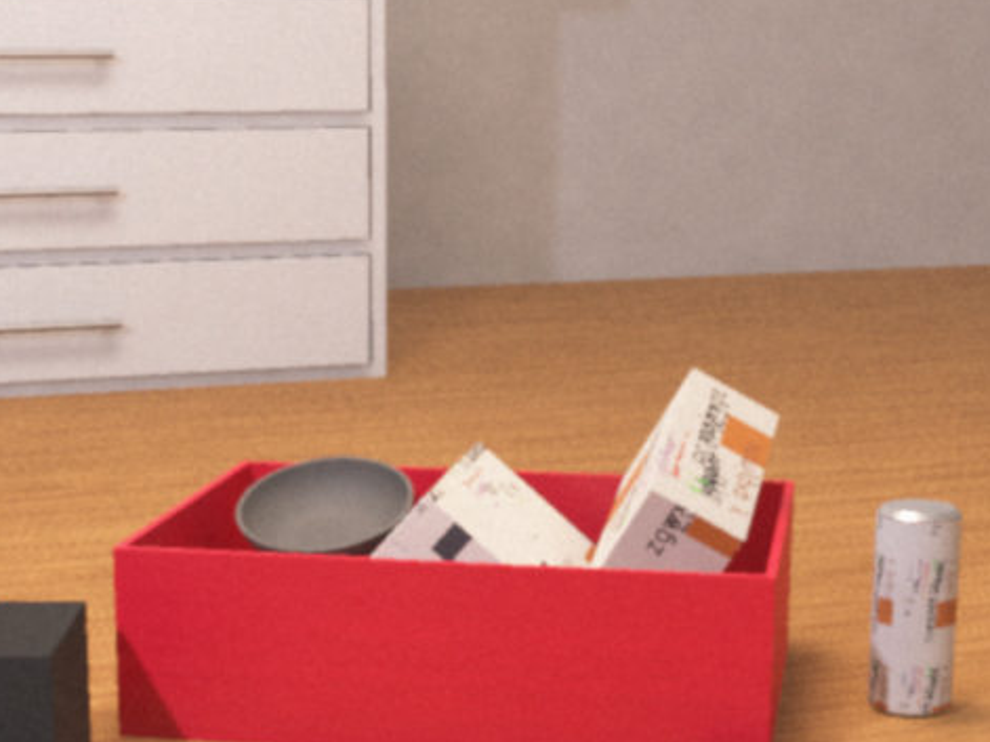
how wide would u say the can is About 0.05 m.
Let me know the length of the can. About 0.14 m.
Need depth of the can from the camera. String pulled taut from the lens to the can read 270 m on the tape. About 1.44 m, going by the photo. Is 270 m a typo?
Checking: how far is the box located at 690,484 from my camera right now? About 1.42 m.
